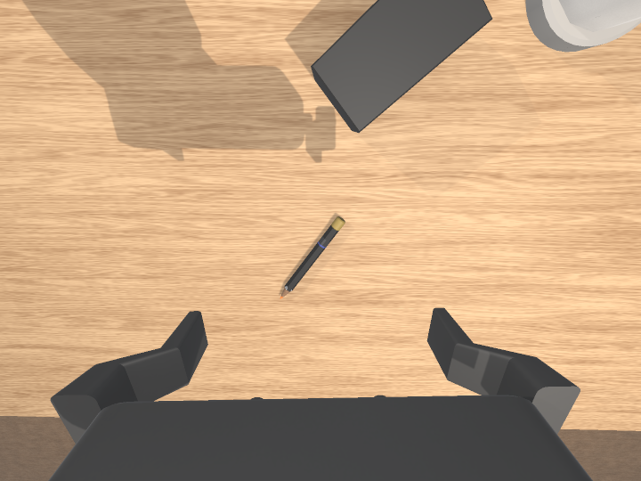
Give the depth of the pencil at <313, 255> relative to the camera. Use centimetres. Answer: Estimated at 28.3 centimeters.
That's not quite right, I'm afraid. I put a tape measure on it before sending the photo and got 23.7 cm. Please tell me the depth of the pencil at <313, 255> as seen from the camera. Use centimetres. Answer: The camera is 23.7 centimeters from the pencil at <313, 255>.
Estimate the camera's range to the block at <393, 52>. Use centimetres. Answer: Depth: 14.1 centimeters.
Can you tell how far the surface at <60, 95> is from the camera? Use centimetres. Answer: The camera is 20 centimeters from the surface at <60, 95>.
